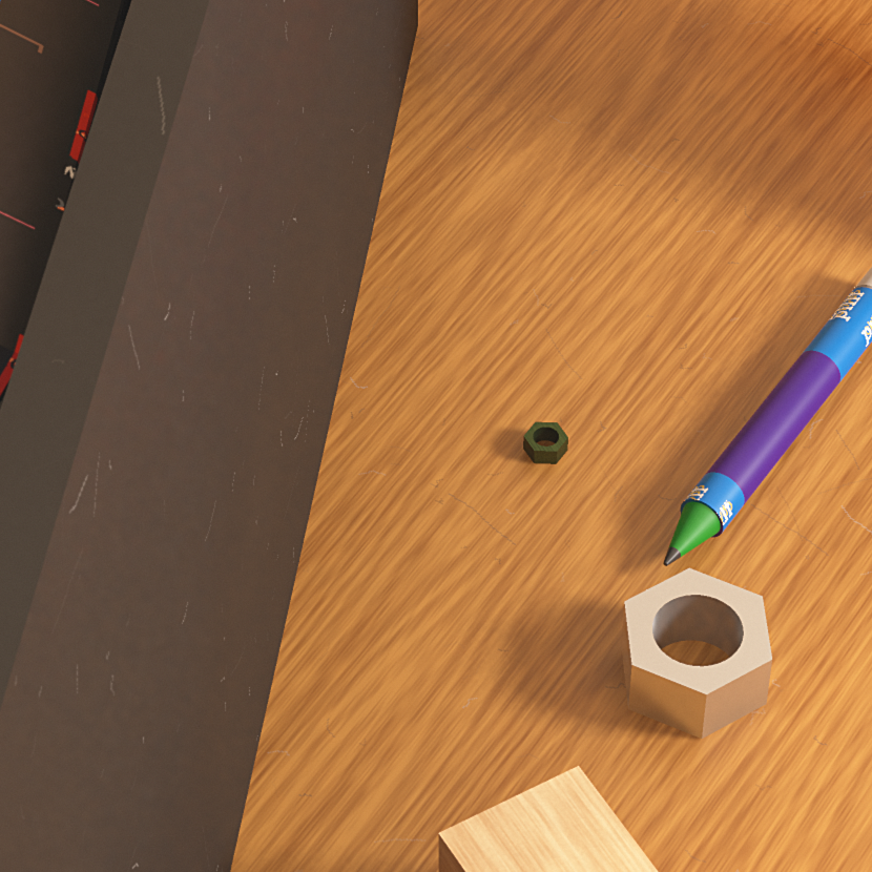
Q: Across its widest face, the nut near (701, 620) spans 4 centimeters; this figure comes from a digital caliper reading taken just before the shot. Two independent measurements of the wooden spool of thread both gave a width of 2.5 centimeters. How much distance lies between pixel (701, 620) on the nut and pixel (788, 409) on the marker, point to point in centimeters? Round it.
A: 8
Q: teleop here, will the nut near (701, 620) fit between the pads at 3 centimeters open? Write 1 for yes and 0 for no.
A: 0
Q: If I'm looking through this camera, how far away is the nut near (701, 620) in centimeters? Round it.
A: 86
